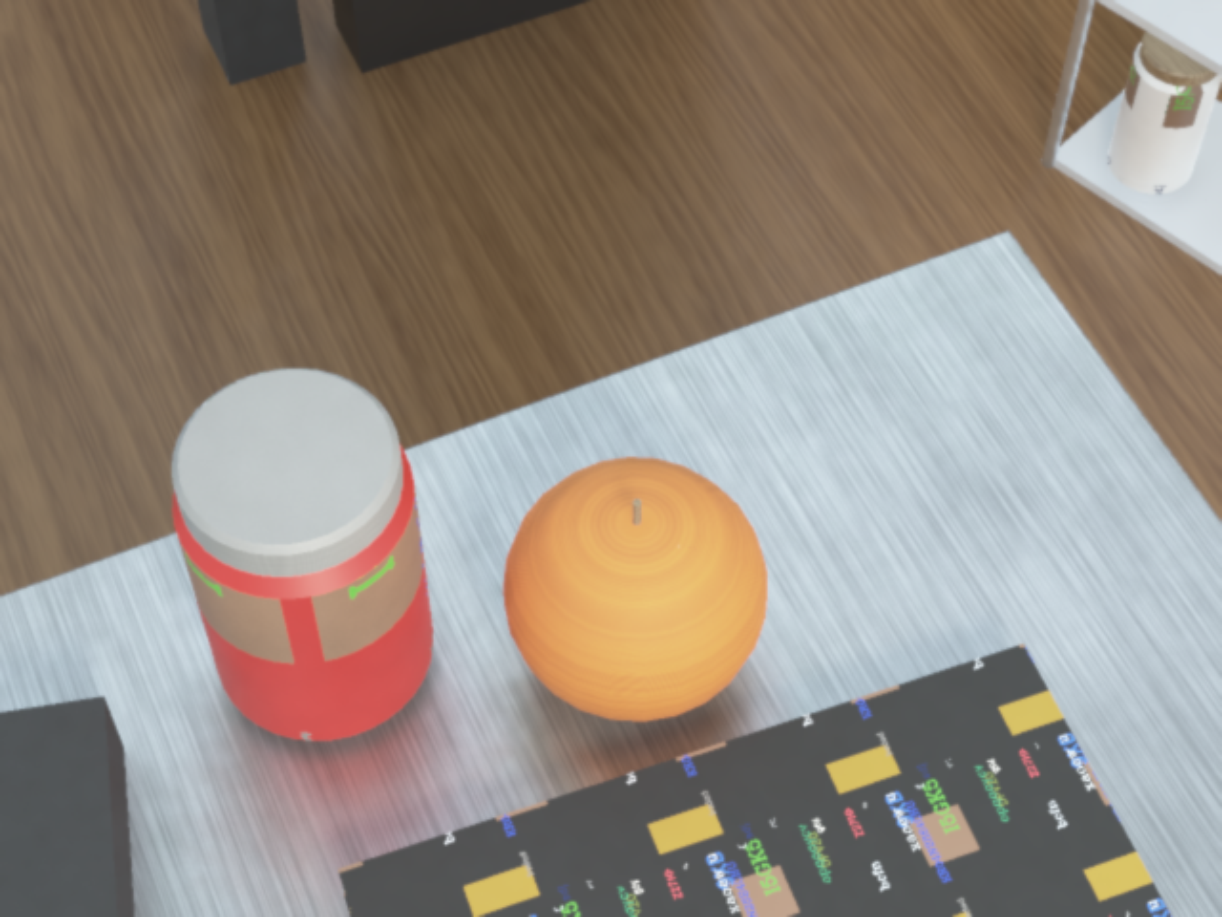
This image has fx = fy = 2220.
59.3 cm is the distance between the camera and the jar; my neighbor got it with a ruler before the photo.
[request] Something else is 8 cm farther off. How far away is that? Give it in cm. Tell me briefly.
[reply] That comes to 67.3 cm.
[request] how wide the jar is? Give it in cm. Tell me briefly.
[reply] 6.5 cm wide.
